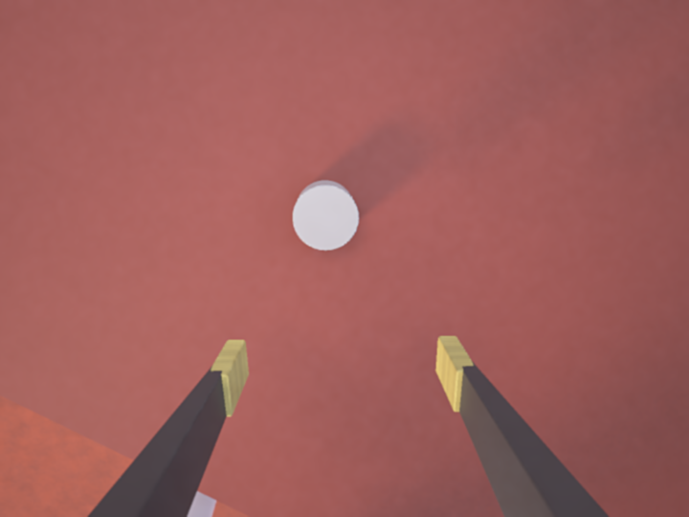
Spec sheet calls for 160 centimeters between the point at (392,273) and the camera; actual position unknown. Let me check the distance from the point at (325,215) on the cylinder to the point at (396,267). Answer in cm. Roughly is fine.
6
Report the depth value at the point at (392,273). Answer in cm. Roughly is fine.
22
